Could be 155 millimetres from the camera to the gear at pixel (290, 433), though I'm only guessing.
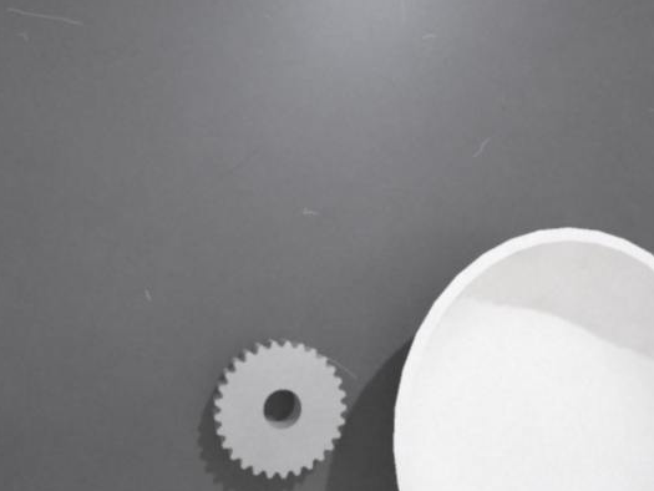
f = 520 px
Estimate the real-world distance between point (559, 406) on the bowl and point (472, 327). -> That's roughly 36 millimetres.
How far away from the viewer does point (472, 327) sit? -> Its depth is about 141 millimetres.
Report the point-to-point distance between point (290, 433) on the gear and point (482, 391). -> They're about 55 millimetres apart.
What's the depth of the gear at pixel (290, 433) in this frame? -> About 123 millimetres.
